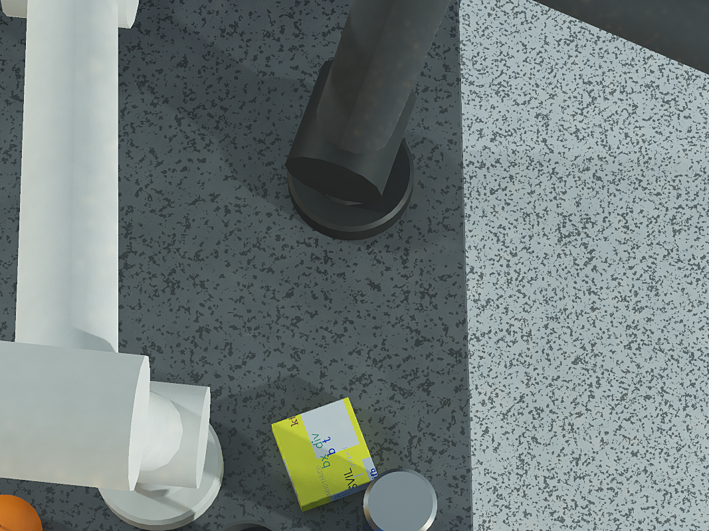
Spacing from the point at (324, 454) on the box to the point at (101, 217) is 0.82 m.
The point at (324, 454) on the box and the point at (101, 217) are 0.82 m apart.
